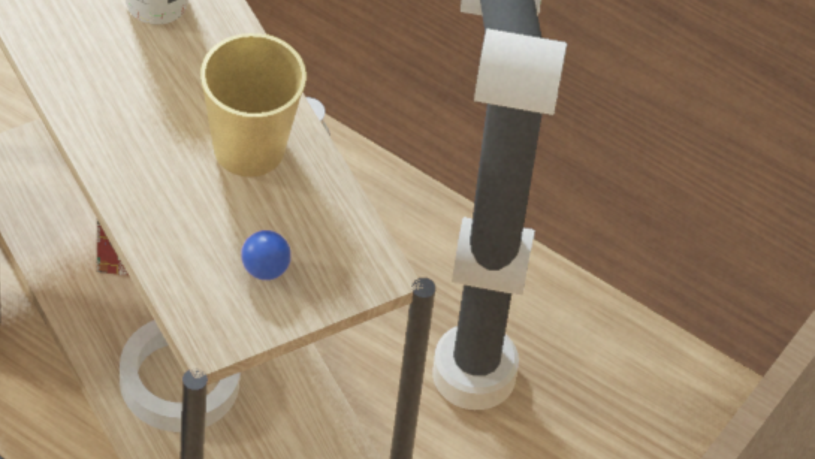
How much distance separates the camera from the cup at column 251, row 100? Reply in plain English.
It's roughly 2.92 metres from the lens.
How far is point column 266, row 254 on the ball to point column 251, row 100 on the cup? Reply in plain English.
Roughly 0.16 metres in a straight line.
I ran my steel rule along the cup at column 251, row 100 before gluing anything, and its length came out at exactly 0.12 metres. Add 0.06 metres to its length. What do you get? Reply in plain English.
That comes to 0.18 metres.
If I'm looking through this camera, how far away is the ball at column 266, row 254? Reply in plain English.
That's 2.89 metres.
